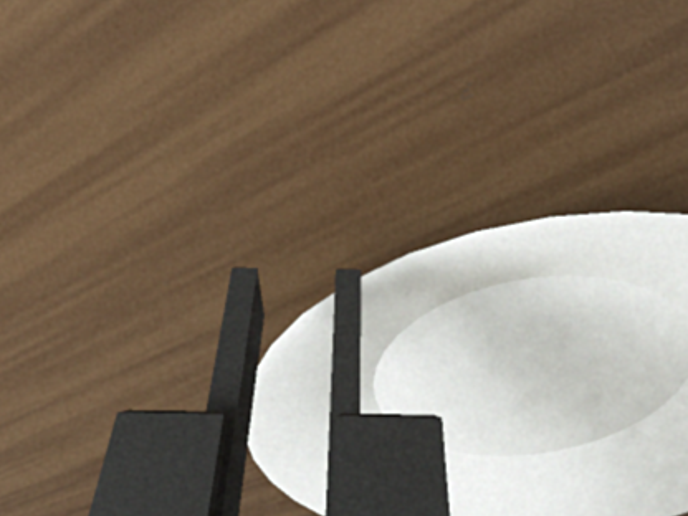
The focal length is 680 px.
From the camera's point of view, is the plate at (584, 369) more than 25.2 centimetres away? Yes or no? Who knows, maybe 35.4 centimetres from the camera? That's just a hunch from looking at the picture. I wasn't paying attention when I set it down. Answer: No.
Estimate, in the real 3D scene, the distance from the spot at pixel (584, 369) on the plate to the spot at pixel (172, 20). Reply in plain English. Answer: Measured in 3D, the distance from the spot at pixel (584, 369) on the plate to the spot at pixel (172, 20) is 13.9 centimetres.
